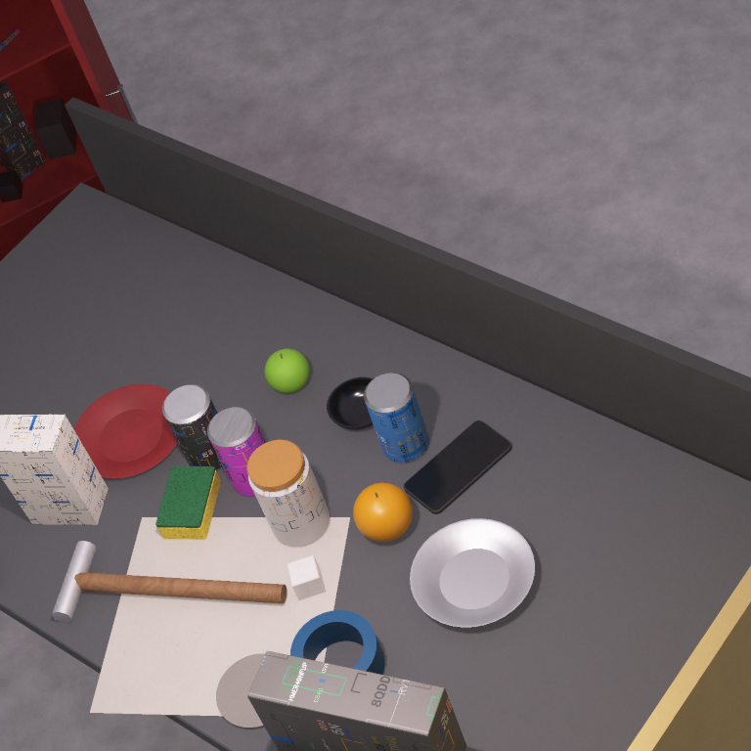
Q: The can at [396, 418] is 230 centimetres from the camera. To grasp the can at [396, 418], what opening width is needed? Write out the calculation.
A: Depth ≈ 230.0 cm, as given
Opposite edges: (373, 425), (420, 410)
Span in pixels = √((420 - 373)² + (425 - 410)²) = 49 px
Focal length ≈ 1720 px
Actual span = depth · span in pixels / focal length = 230.0 · 49 / 1720 = 6.6 cm
